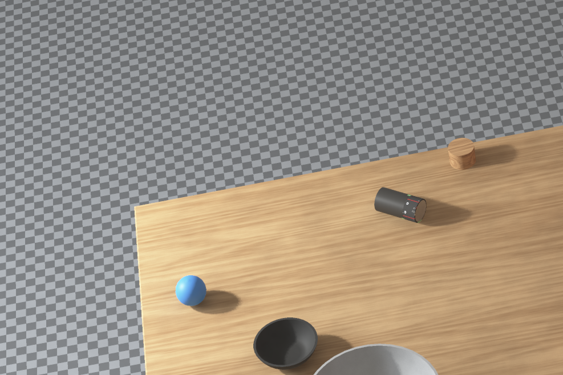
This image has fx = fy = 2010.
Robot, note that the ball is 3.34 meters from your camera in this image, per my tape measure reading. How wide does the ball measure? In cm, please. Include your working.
Depth = 334.0 cm (given)
Edge pixels: (175, 290), (206, 290)
Apparent span = 206 - 175 = 31 px
True span = depth * apparent span / focal length = 334.0 * 31 / 2010 = 5.2 cm
